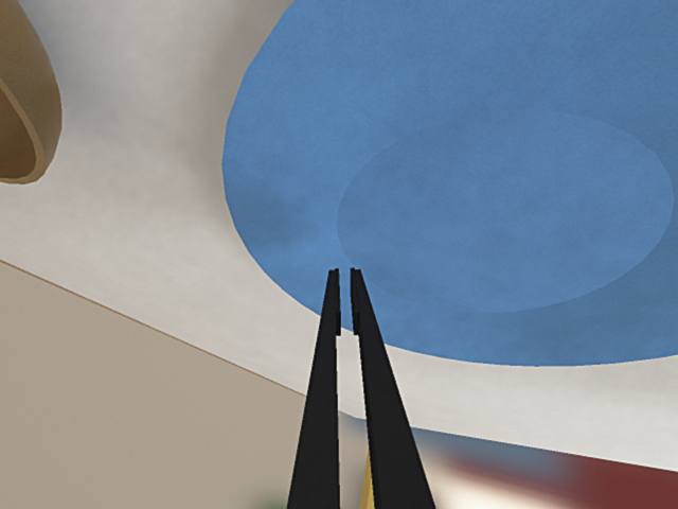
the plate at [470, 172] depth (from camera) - 0.11 m
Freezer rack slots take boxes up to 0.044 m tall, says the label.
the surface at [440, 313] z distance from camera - 0.19 m
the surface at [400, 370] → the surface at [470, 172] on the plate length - 0.29 m
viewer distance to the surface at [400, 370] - 0.33 m
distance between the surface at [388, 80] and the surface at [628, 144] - 0.08 m
